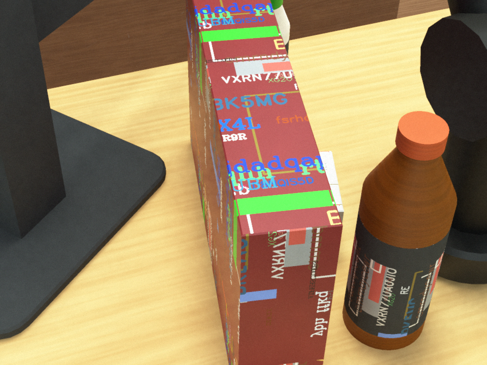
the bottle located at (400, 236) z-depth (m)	0.544
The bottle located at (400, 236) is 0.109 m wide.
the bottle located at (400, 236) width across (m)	0.109
